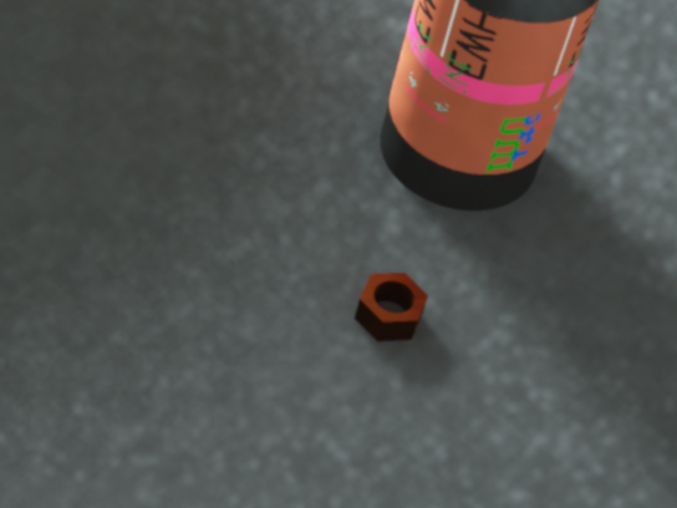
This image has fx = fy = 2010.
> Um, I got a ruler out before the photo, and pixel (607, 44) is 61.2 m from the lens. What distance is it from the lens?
That 61.2 m doesn't fit this picture. I'd estimate 61.2cm.
